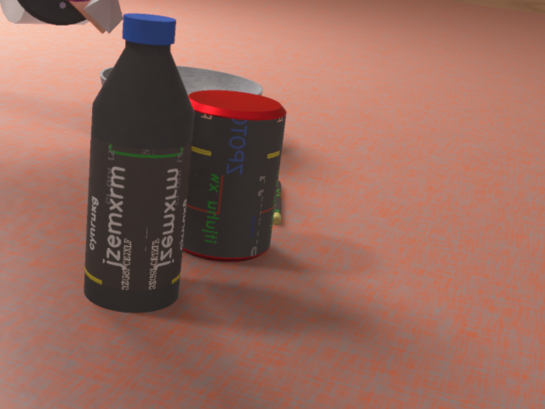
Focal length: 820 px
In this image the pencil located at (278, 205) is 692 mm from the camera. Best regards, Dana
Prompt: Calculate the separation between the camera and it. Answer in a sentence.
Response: The camera is separated from the pencil located at (278, 205) by 692 mm.

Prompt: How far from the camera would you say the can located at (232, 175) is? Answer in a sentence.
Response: The range from the camera to the can located at (232, 175) is 558 mm.

